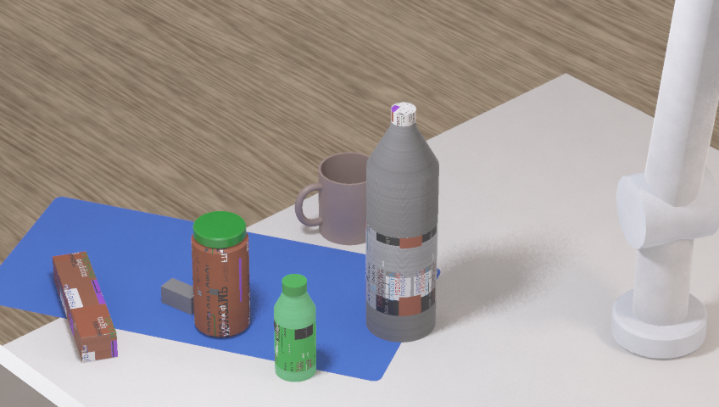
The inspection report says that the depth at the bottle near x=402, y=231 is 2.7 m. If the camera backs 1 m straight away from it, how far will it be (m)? 3.7 m.
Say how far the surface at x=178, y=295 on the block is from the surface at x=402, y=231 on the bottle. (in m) Around 0.3 m.
